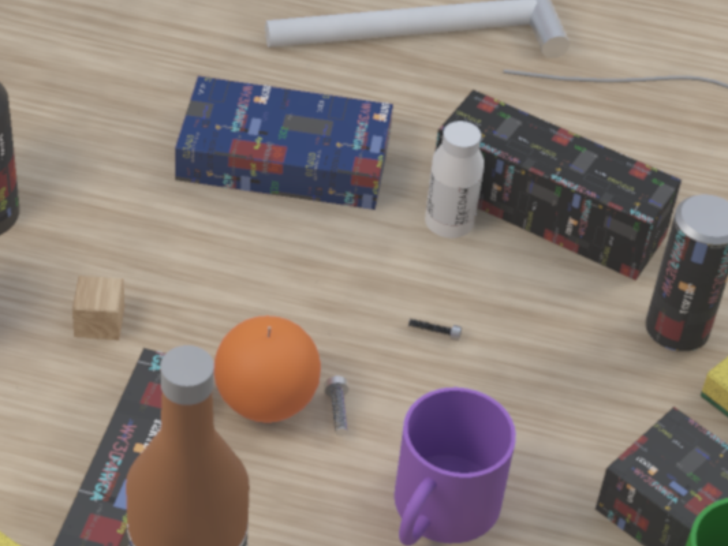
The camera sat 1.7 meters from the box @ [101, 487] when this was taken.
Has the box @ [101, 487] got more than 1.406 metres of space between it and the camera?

yes

